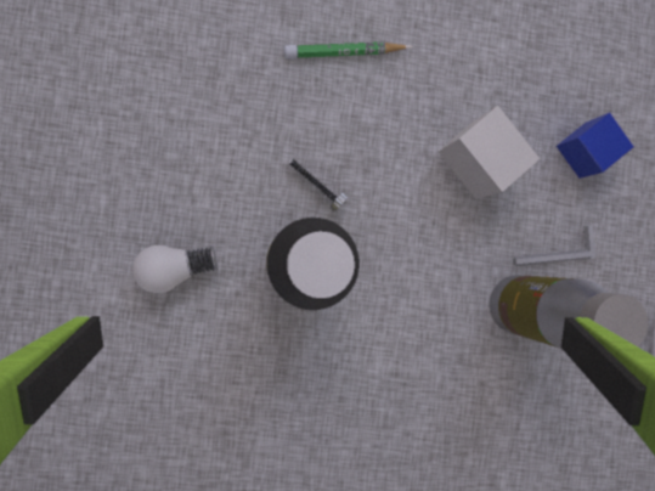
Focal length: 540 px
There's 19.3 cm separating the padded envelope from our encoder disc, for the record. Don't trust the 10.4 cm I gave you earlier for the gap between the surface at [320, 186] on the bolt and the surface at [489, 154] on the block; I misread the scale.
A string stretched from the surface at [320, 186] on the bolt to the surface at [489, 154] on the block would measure 11.1 cm.
